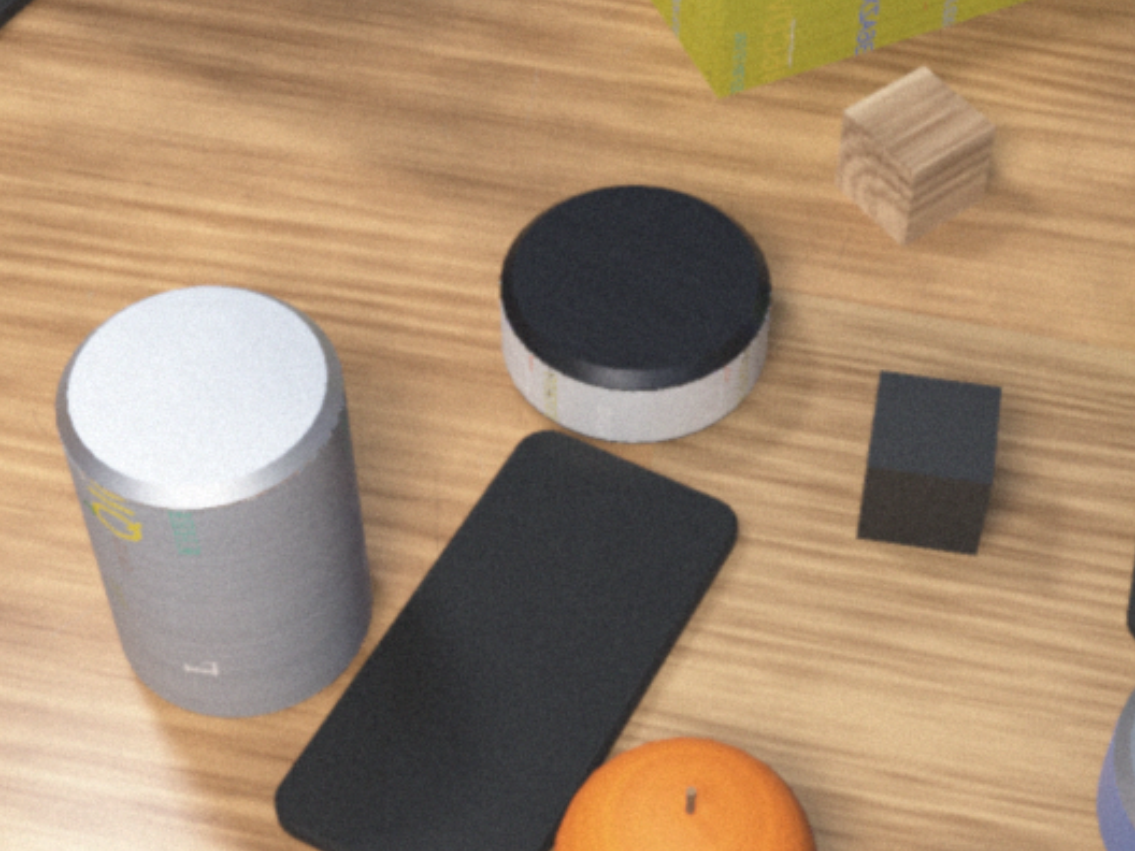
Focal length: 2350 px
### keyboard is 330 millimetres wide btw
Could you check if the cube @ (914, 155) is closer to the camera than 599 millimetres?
no

